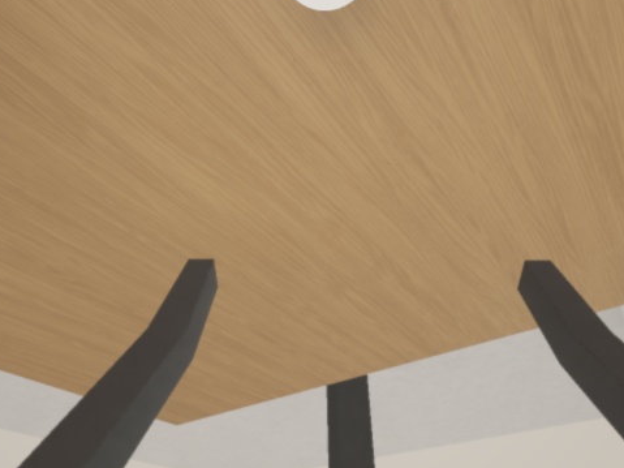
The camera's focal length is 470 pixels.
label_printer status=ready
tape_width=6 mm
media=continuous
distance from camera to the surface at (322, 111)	392 mm
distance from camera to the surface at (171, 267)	573 mm
